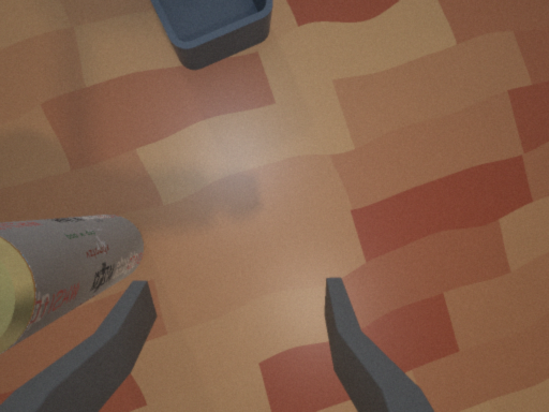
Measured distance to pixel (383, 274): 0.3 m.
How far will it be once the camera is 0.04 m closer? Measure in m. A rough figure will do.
0.26 m

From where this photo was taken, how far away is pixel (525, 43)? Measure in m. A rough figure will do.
0.31 m

